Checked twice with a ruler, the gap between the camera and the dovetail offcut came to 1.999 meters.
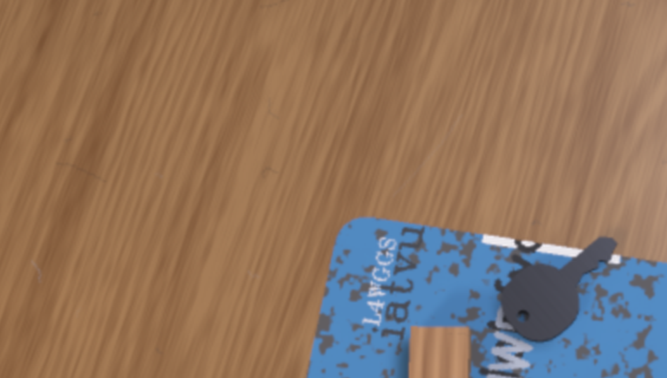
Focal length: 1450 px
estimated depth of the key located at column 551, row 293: 0.464 meters
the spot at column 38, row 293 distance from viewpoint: 0.498 meters
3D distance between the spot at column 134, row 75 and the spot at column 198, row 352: 0.103 meters
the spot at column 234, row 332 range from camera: 0.483 meters
